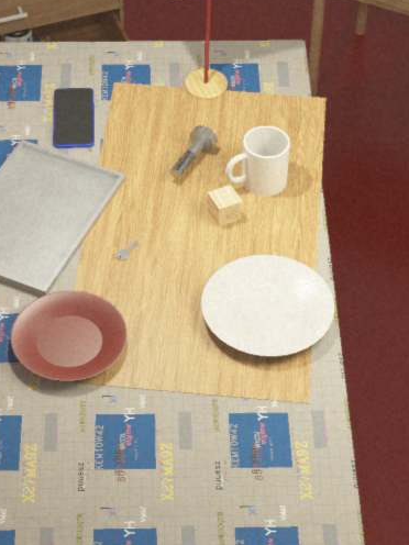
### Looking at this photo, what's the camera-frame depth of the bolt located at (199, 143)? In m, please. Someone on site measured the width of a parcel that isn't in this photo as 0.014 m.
2.78 meters.

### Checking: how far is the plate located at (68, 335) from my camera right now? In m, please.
2.53 meters.

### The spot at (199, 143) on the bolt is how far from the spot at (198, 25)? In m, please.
1.78 meters.

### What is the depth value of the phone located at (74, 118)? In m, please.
2.85 meters.

